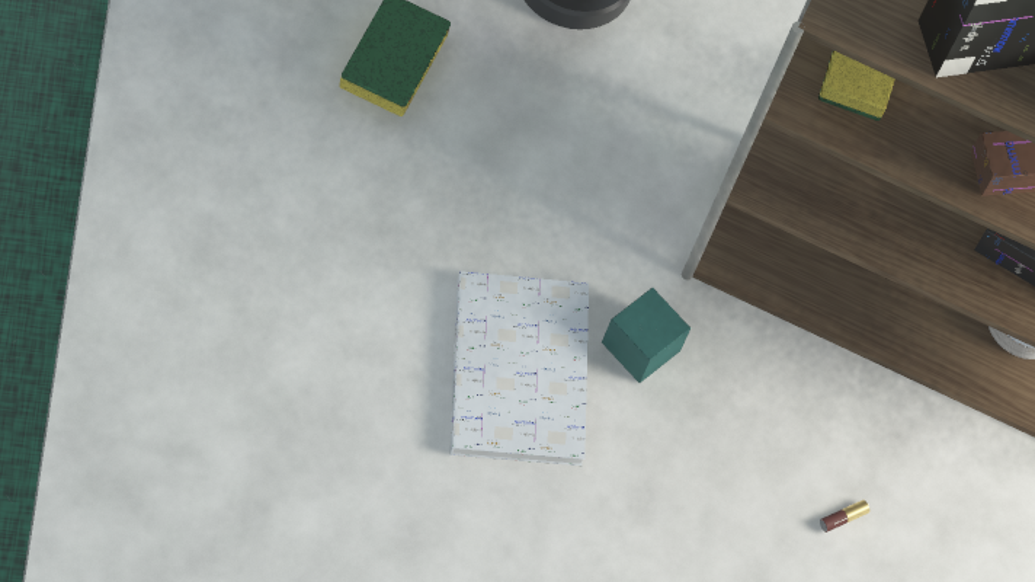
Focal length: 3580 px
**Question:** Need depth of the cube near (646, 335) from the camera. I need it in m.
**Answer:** 3.51 metres

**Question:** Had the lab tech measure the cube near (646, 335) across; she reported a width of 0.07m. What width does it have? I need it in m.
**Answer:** 0.07 metres

